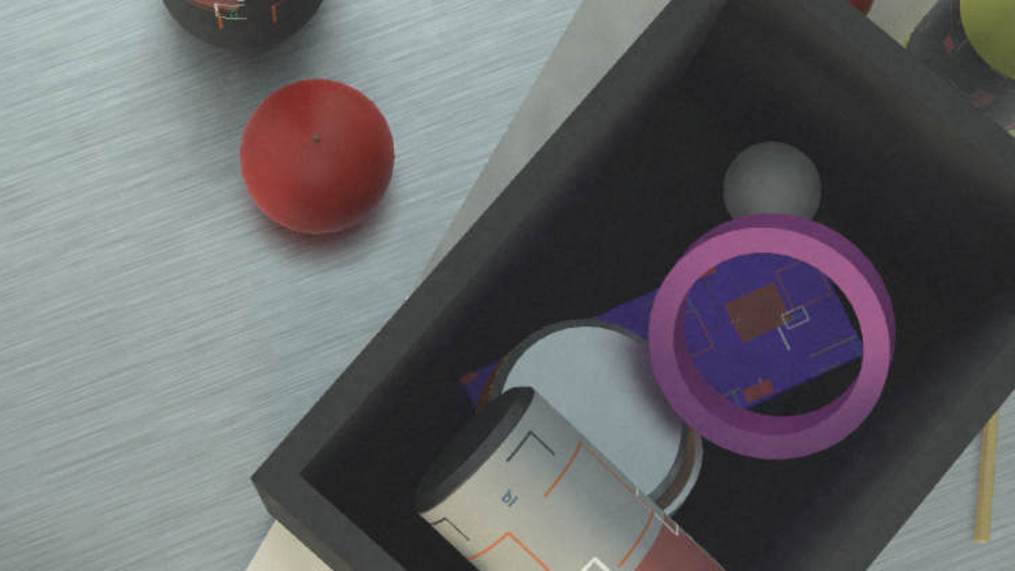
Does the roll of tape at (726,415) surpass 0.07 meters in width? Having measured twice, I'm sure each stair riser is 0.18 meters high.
Yes
